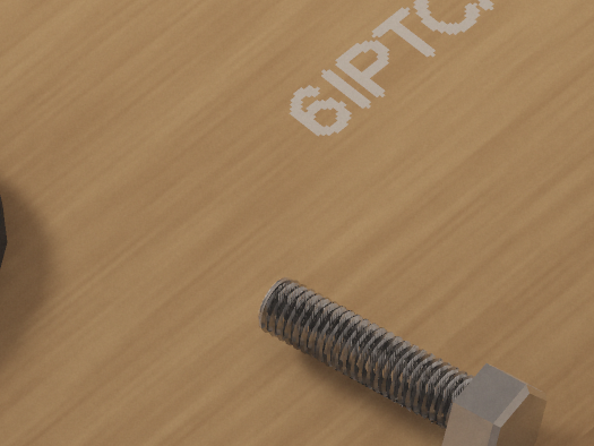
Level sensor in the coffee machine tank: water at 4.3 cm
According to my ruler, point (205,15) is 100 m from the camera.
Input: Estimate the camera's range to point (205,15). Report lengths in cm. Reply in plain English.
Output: It looks closer to 103.4 cm, so I'd double-check that 100 m.
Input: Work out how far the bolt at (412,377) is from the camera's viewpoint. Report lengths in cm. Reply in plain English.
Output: 97 cm from the camera.
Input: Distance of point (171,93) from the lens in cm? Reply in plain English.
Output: Point (171,93) sits about 102.5 cm away.
